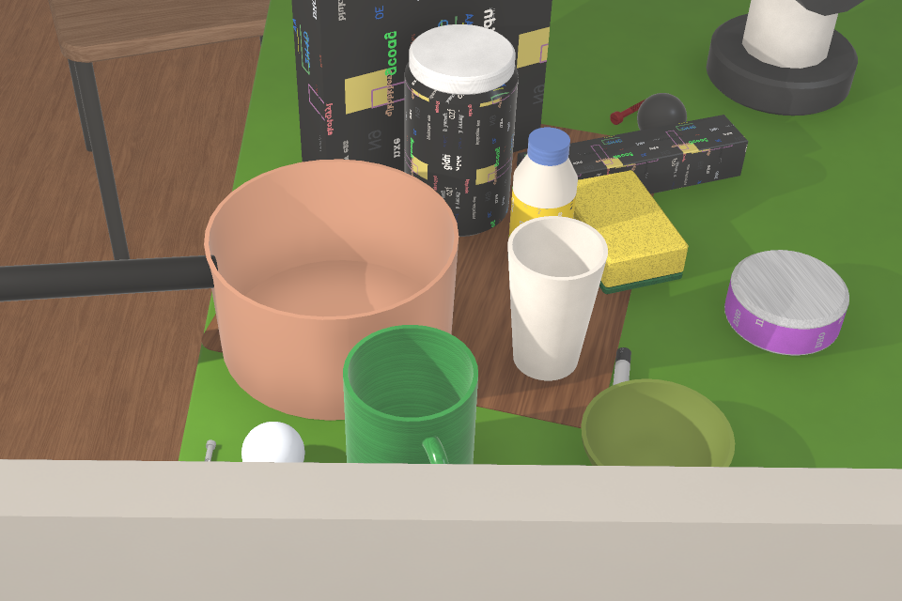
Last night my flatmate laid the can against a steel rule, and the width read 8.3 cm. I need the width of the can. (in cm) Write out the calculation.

Real size = 8.3 cm (your figure)
Answer: 8.3 cm
